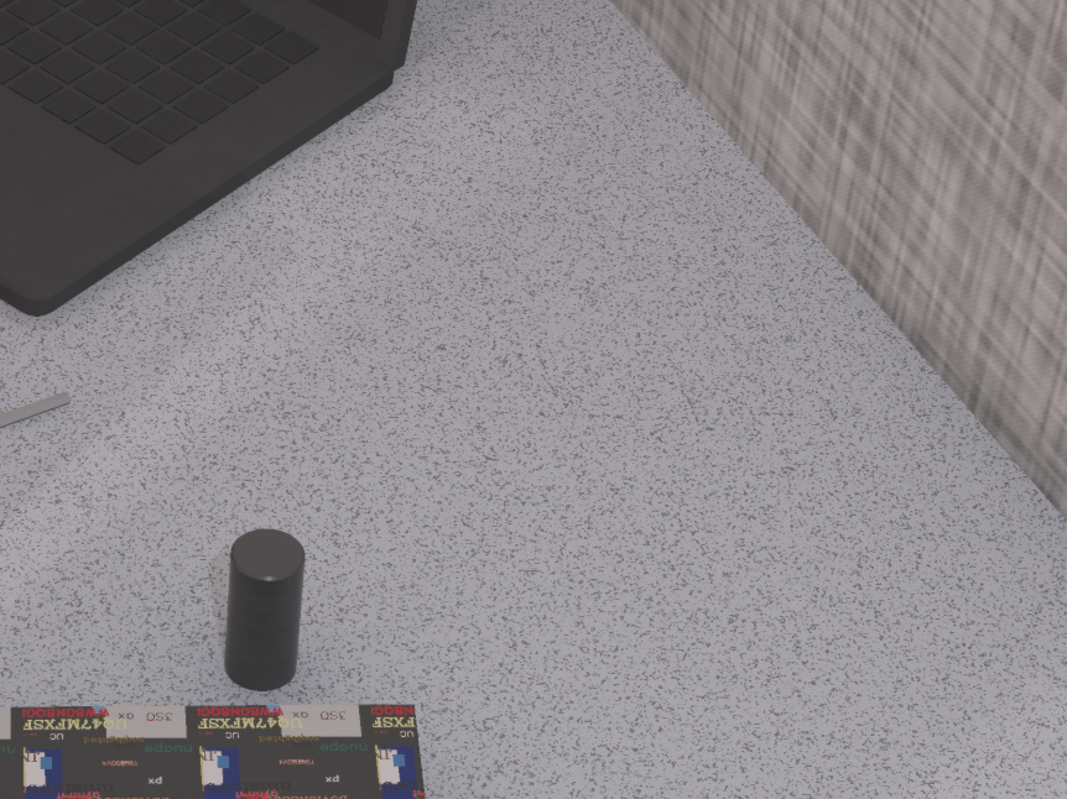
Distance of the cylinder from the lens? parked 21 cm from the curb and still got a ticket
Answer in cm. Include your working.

Real size ≈ 2.4 cm
Opposite edges: (228, 607), (299, 612)
Size in the image = sqrt((299 - 228)^2 + (612 - 607)^2) = 71 px
Focal length ≈ 3620 px
Depth = focal length * real size / size in the image = 3620 * 2.4 / 71 = 122.4 cm
